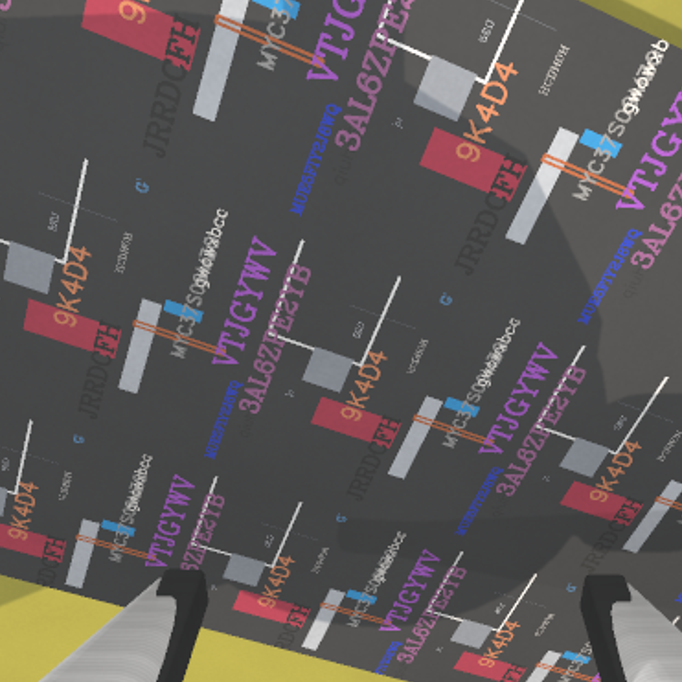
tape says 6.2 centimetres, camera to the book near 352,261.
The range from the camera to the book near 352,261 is 6.2 centimetres.
